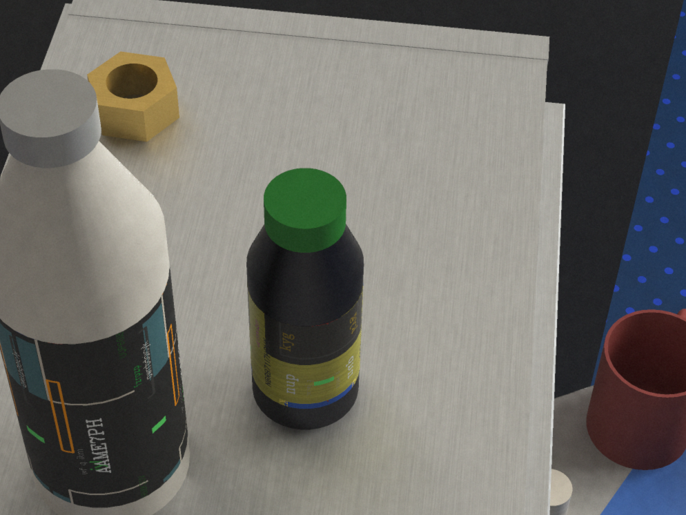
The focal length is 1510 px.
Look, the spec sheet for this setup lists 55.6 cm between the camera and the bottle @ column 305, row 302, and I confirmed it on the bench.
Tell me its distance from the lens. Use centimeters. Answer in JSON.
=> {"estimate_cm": 55.6}
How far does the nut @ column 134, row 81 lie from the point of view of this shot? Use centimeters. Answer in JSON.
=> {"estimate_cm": 73.9}
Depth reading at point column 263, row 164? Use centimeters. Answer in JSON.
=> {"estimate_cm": 71.6}
